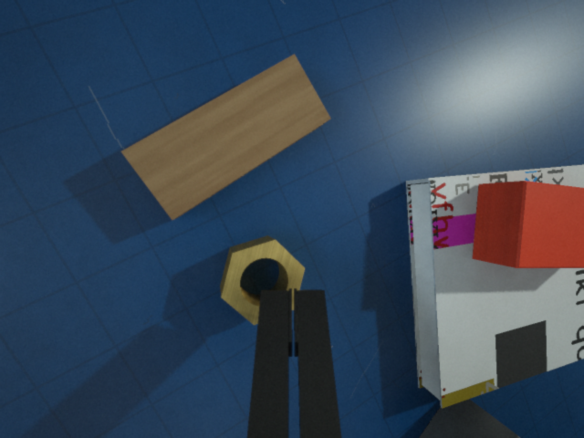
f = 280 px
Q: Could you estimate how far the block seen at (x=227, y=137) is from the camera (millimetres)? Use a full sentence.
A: The range from the camera to the block seen at (x=227, y=137) is 113 mm.
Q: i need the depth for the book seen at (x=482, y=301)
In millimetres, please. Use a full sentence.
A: Relative to the camera, the book seen at (x=482, y=301) sits at a depth of 152 mm.
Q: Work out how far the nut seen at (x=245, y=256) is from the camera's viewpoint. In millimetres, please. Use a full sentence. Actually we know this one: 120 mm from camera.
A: The distance between the lens and the nut seen at (x=245, y=256) is 120 mm.
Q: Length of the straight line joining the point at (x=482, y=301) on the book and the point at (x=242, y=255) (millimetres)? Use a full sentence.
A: The Euclidean distance from the point at (x=482, y=301) on the book to the point at (x=242, y=255) measures 134 mm.
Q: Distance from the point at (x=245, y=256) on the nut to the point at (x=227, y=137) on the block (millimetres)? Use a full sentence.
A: The segment joining the point at (x=227, y=137) on the block and the point at (x=245, y=256) on the nut has a length of 50 mm.
